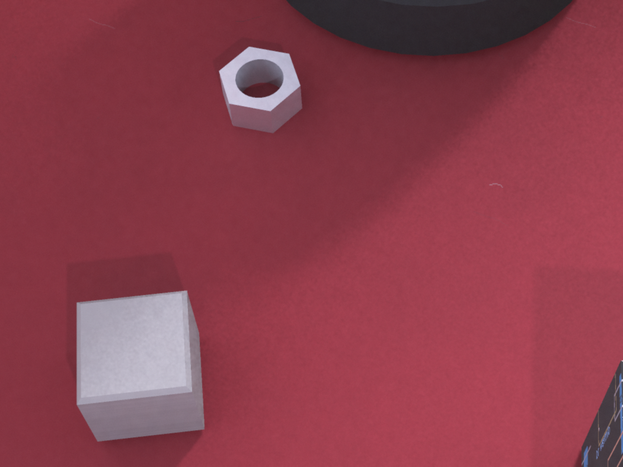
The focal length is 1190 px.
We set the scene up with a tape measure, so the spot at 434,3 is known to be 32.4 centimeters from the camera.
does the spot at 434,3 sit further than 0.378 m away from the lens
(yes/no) No.
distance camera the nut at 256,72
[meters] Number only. 0.34
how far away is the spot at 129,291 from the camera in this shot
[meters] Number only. 0.312
